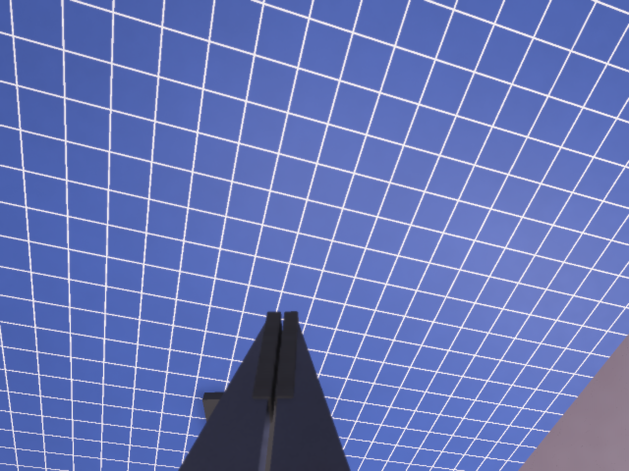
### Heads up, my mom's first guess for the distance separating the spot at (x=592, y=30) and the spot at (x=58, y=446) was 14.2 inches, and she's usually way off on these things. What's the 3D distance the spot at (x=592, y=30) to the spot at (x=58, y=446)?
19.4 inches.

